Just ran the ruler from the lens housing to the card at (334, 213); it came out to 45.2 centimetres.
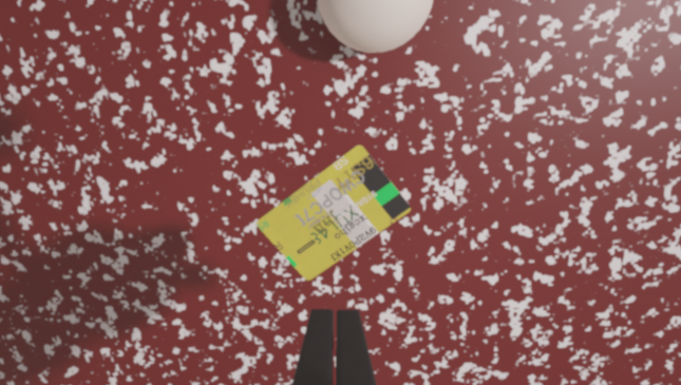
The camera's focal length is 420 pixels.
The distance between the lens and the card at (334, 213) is 45.2 centimetres.
